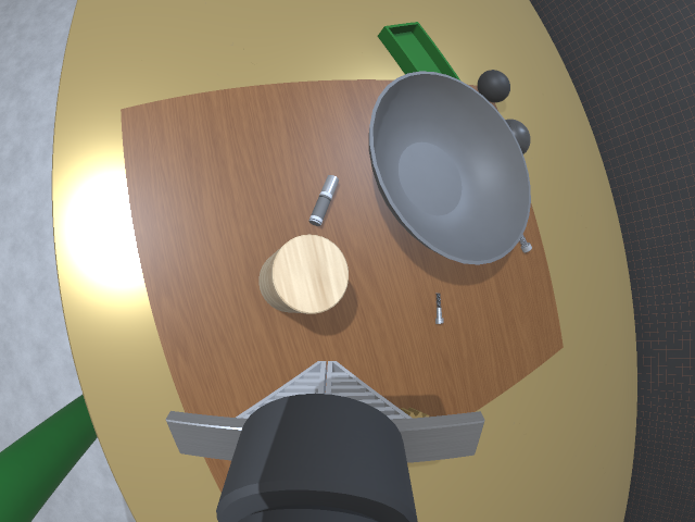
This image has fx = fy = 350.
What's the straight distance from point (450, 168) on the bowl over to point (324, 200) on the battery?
Approx. 148 mm.
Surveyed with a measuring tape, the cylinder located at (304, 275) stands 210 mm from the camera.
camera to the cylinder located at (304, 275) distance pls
210 mm.
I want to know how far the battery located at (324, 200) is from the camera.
Approx. 281 mm.
